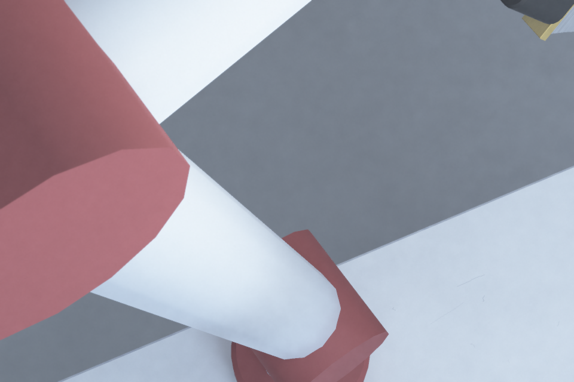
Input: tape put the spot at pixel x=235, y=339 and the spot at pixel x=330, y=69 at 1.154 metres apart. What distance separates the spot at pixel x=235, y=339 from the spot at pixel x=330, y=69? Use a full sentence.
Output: The 3D distance between the spot at pixel x=235, y=339 and the spot at pixel x=330, y=69 comes to 1.154 metres.
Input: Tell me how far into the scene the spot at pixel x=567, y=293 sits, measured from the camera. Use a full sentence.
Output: Seen from the camera, the spot at pixel x=567, y=293 lies at a depth of 0.778 metres.
